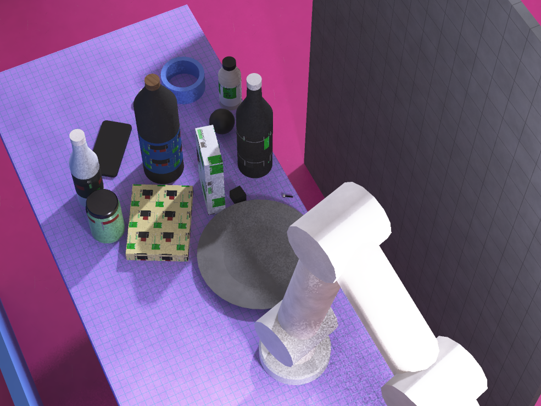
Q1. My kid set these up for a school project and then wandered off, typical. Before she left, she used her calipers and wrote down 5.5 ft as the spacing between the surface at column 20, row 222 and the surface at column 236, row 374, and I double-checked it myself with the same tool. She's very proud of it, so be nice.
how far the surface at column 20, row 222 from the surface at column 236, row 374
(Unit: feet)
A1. 5.5 ft, going by the figure you gave.

